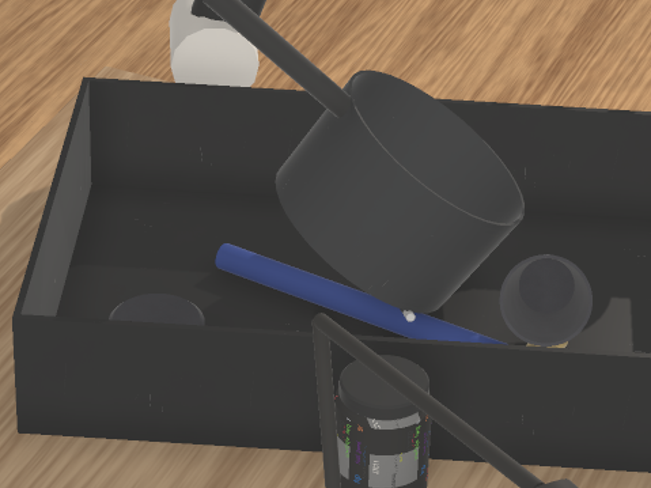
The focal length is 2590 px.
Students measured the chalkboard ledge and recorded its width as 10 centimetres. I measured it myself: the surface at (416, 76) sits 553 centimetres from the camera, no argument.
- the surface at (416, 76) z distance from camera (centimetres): 553
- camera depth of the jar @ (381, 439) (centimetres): 251
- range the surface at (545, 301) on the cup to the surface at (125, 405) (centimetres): 49
